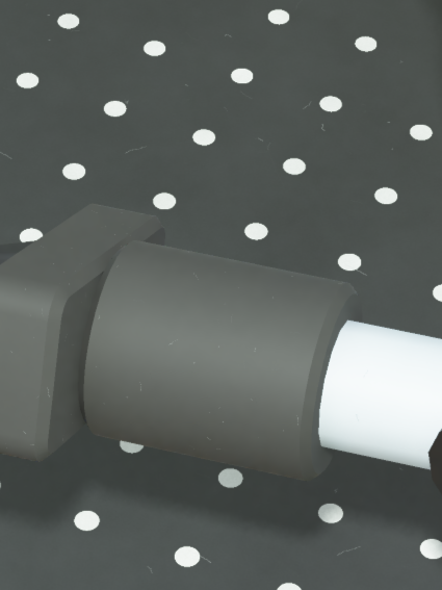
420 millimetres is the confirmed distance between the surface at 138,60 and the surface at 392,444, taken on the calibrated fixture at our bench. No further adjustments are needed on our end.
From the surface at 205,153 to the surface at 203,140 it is 8 millimetres.
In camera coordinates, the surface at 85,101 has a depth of 1290 millimetres.
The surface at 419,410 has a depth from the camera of 919 millimetres.
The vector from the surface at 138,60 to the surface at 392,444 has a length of 420 millimetres.
